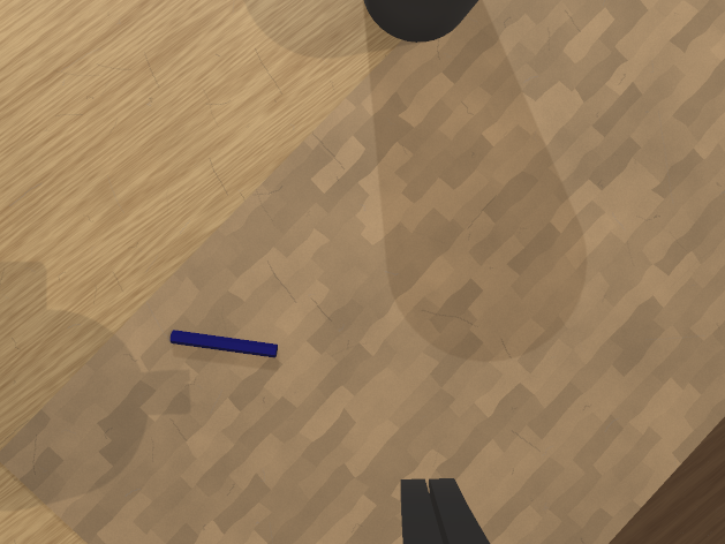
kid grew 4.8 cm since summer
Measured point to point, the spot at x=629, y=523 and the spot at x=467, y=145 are 107 cm apart.
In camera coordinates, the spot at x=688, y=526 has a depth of 113.9 cm.
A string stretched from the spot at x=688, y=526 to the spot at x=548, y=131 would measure 110.9 cm.
